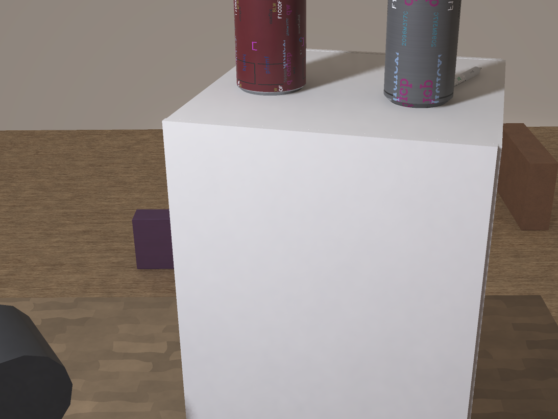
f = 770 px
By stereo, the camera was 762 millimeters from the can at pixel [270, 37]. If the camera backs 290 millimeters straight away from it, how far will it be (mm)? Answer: 1052 millimeters
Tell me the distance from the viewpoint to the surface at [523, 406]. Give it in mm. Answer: approx. 1176 millimeters
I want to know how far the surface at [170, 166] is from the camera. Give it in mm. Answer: approx. 736 millimeters
